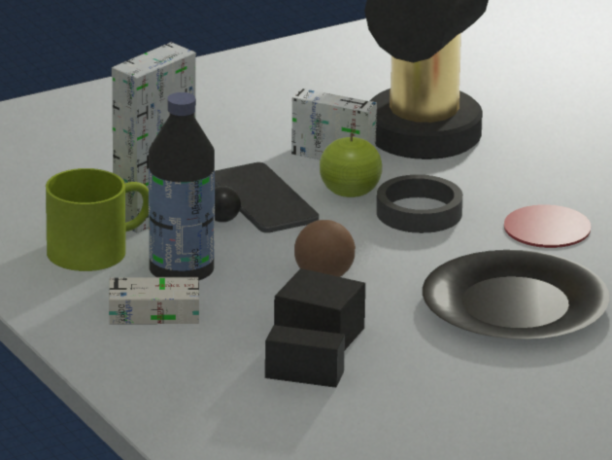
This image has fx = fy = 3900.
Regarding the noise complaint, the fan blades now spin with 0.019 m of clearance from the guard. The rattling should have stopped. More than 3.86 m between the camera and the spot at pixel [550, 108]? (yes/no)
yes
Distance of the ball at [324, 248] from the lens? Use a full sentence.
Measured from the camera, the ball at [324, 248] is 4.13 m away.
